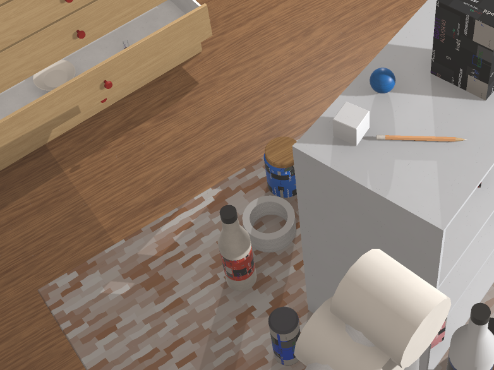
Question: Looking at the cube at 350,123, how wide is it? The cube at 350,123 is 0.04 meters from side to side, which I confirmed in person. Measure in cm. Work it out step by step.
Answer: Physical span = 4.0 cm (given)
There's nothing to calculate: the width is 4.0 cm.
